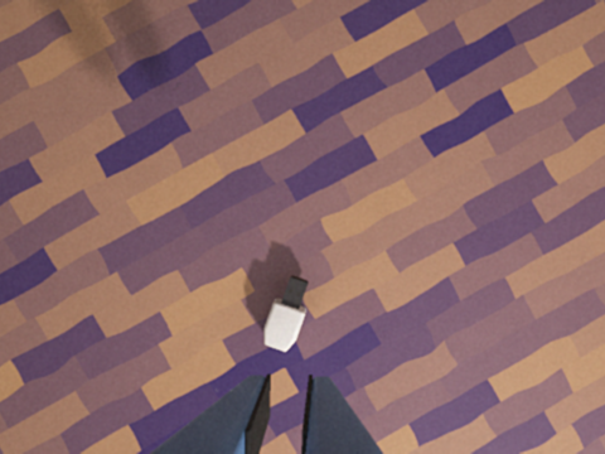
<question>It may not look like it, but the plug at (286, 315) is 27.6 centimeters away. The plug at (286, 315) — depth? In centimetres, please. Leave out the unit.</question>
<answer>27.6</answer>
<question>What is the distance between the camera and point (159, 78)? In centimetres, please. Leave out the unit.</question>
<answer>29.3</answer>
